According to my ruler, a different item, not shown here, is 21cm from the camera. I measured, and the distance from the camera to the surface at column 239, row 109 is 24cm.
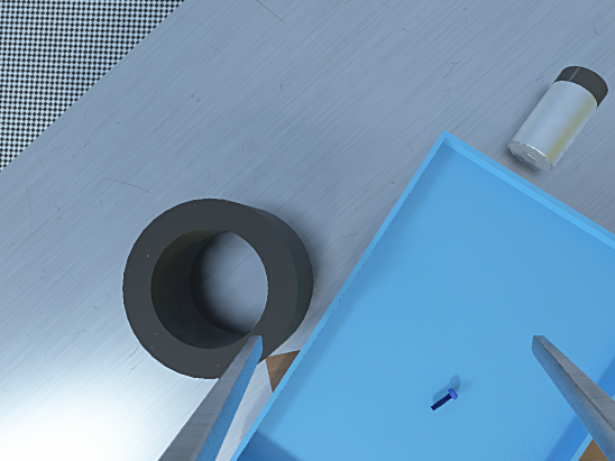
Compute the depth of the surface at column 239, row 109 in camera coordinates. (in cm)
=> 24cm
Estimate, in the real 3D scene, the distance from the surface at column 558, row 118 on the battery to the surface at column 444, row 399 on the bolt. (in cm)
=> 15.3cm
